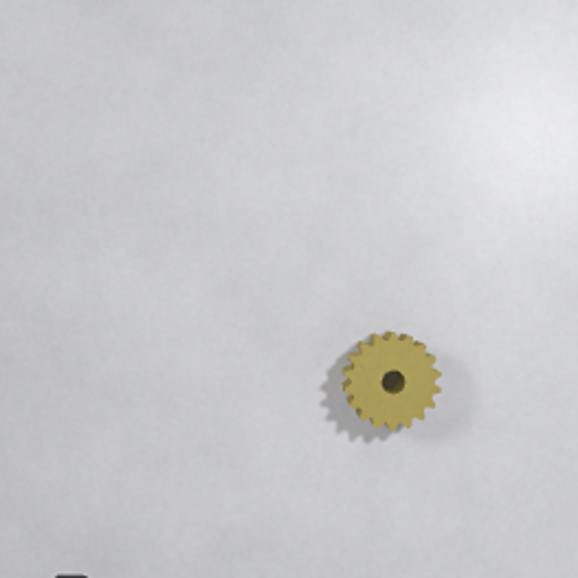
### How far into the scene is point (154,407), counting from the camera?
around 15.5 inches

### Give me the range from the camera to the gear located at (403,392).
around 14.7 inches

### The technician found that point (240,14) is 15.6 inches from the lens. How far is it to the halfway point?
7.8 inches

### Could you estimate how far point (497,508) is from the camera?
around 15.6 inches

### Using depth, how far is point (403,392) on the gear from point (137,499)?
around 5.3 inches

